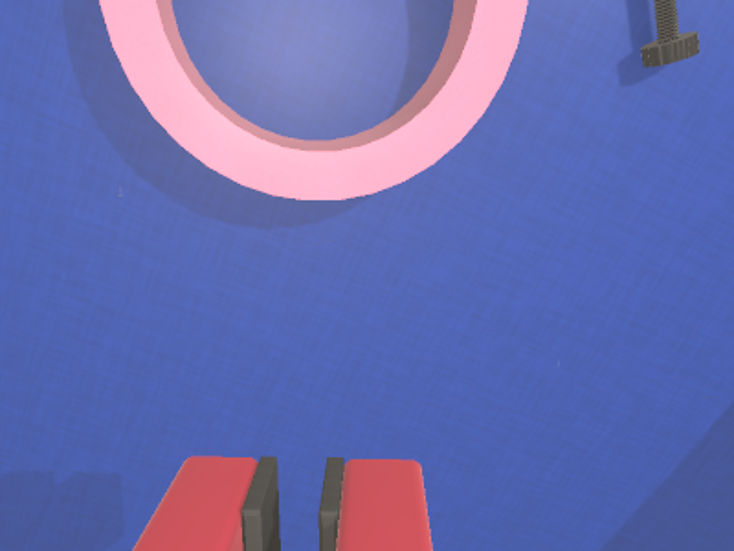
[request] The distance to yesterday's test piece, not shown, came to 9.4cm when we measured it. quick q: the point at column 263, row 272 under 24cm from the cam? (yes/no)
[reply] Yes.
